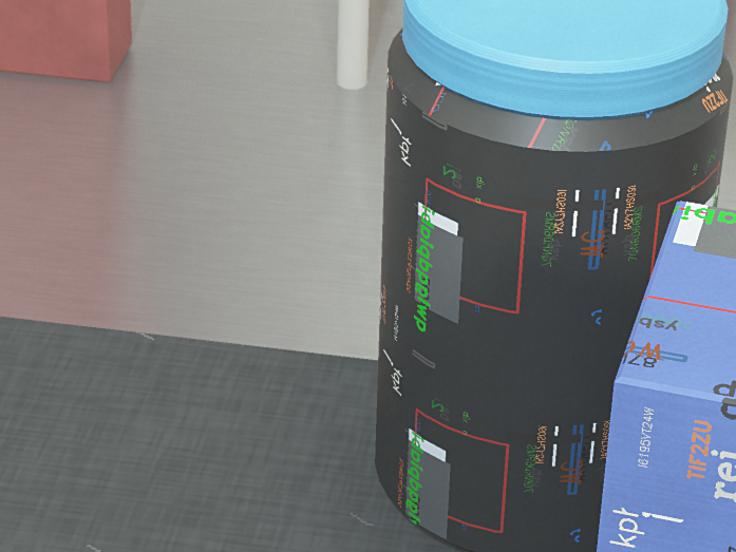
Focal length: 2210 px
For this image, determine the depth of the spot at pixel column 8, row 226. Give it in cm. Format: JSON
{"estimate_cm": 184.8}
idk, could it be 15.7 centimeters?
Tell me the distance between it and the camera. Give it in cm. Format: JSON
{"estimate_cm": 184.8}
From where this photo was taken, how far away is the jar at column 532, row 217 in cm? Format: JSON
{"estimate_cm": 50.3}
